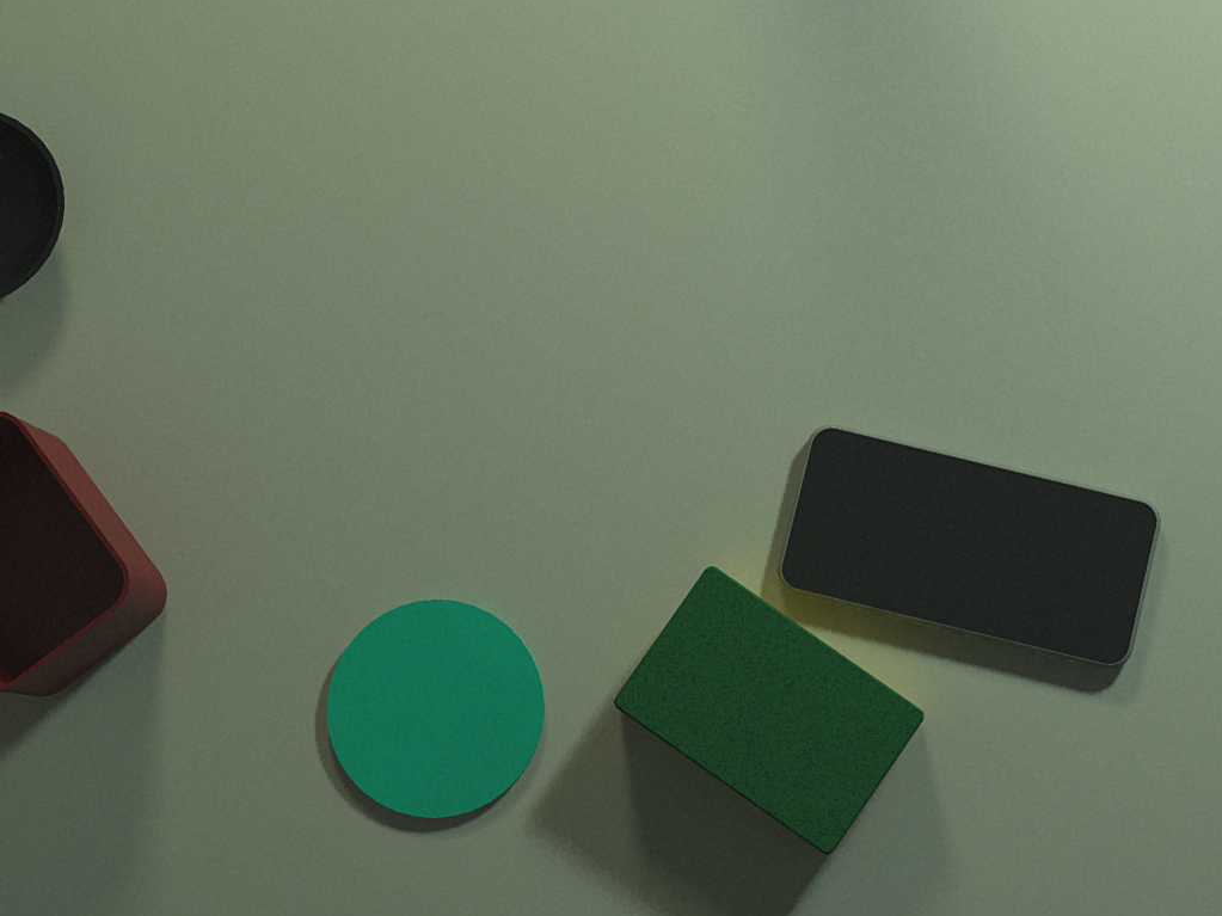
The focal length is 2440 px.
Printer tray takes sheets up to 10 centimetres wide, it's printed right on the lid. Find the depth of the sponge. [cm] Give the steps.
Real span ≈ 6.9 cm
Opposite edges: (720, 780), (819, 639)
Span in pixels = √((819 - 720)² + (780 - 639)²) = 172 px
Distance from the camera = focal length · real span / span in pixels = 2440 · 6.9 / 172 = 97.9 cm
